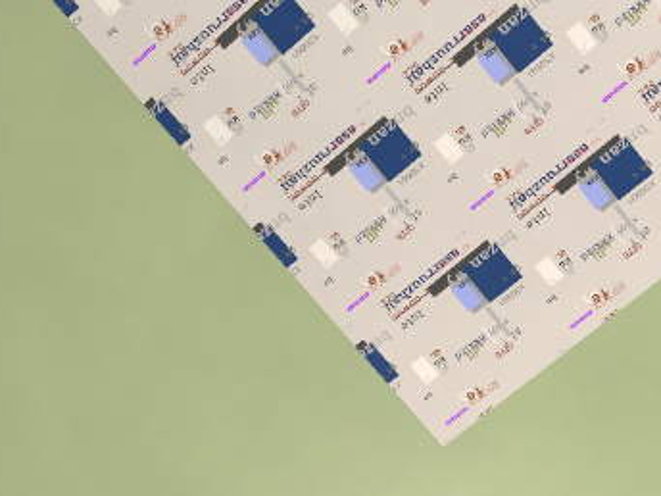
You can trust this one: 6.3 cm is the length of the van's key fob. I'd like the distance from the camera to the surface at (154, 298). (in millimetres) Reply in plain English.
About 327 mm from the camera.
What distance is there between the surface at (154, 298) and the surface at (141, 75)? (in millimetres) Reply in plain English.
Straight line: 94 mm.
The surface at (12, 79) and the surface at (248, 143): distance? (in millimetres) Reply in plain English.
Looks like 101 mm.
